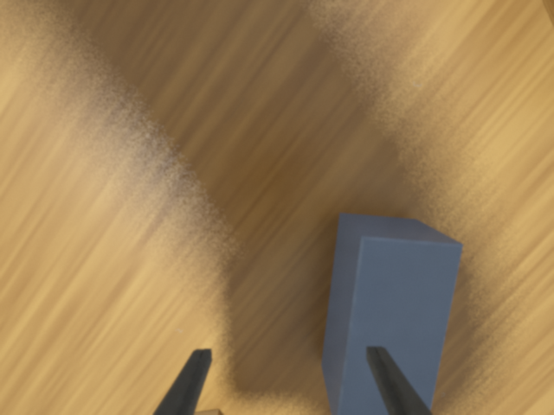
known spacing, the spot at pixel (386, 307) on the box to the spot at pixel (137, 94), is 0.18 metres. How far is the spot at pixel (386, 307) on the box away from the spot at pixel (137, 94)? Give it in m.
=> 0.18 metres
